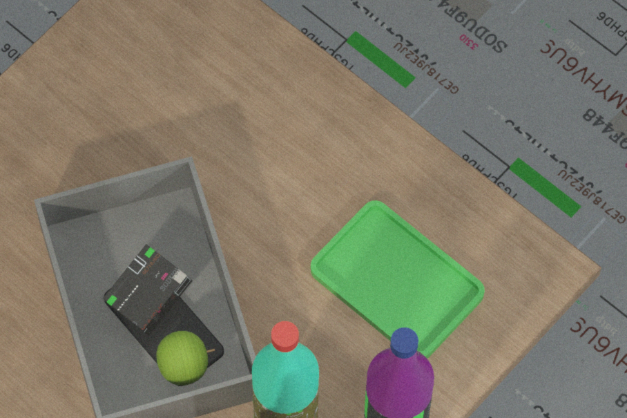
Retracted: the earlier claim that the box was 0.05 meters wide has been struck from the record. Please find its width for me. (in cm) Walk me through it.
Distance from the camera ~ 304.6 cm
Endpoints: (124, 271), (170, 308)
Size in the image = sqrt((170 - 124)**2 + (308 - 271)**2) = 59 px
Focal length ~ 2520 px
Real size = distance from the camera * size in the image / focal length = 304.6 * 59 / 2520 = 7.1 cm
